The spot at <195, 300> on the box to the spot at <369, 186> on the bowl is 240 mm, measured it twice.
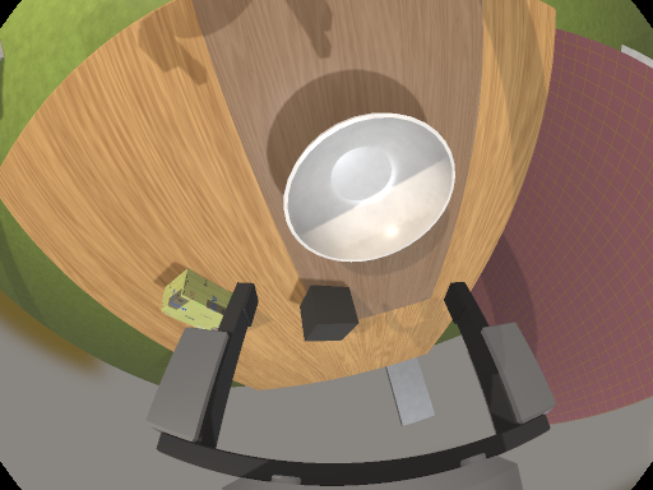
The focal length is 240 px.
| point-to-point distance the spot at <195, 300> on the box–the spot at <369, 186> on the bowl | 240 mm |
